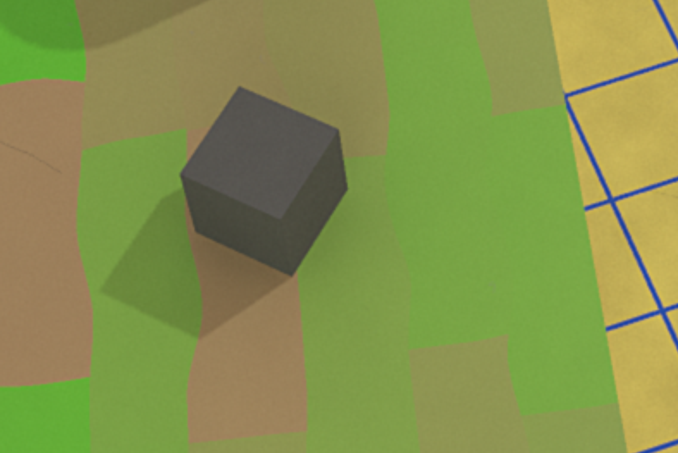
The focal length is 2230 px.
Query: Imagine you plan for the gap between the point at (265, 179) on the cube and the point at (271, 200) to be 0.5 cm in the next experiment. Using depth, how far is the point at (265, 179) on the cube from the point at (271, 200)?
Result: around 0.9 cm
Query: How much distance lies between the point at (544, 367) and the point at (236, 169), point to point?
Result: around 13.8 cm
